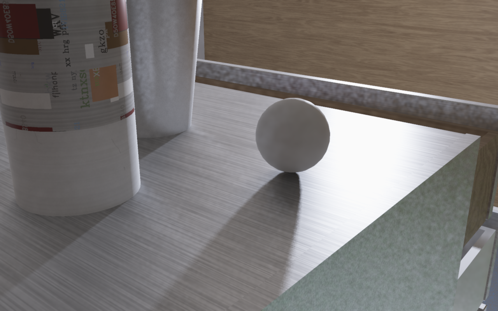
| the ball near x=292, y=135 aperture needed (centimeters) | 3.8 |
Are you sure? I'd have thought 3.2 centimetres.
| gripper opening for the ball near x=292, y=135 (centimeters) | 3.8 |
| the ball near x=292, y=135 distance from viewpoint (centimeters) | 26.3 |
